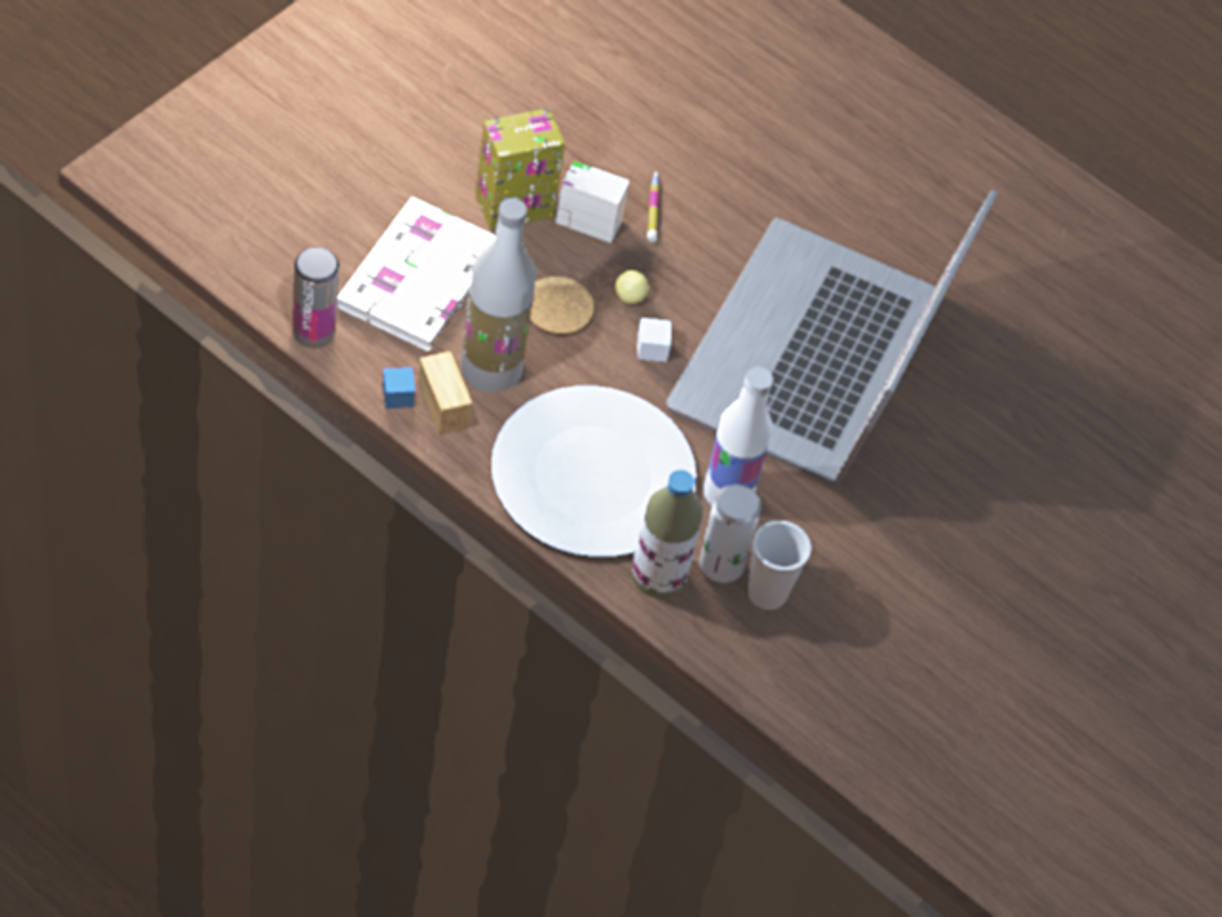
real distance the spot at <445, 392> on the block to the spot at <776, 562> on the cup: 0.44 m
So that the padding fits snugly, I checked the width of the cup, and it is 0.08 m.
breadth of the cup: 0.08 m
